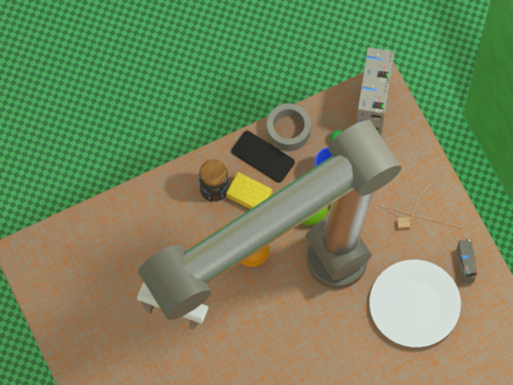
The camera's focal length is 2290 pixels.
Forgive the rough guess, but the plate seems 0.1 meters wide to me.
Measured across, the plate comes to 0.21 meters.
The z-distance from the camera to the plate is 5.39 meters.
